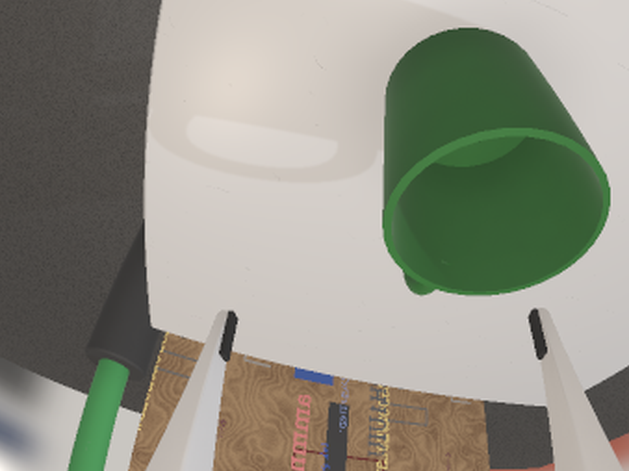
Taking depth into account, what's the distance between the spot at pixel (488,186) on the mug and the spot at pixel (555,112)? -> I get 0.089 metres.
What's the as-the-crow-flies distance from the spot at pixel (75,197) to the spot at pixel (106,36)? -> Straight line: 0.757 metres.
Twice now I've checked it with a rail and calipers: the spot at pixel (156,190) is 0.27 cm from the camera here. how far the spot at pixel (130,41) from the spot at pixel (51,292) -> About 1.812 metres, straight-line.
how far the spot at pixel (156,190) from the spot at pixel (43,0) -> approx 1.156 metres
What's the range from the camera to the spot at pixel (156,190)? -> Roughly 0.265 metres. The 0.27 cm figure must have the wrong number or unit.
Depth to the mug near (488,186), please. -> The camera is 0.198 metres from the mug near (488,186).
